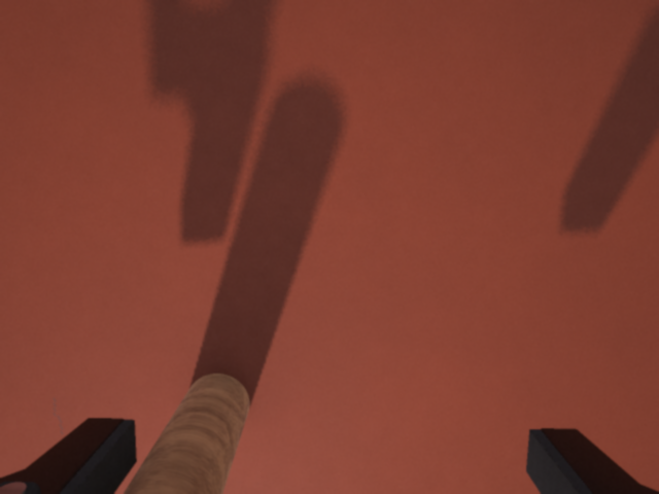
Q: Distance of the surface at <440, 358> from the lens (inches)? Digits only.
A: 5.4
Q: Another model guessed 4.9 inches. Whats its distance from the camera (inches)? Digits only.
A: 5.4
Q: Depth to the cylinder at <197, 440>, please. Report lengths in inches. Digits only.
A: 4
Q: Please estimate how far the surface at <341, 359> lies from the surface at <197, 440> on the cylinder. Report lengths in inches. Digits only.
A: 1.9
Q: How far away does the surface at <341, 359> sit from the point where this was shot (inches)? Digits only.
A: 5.4
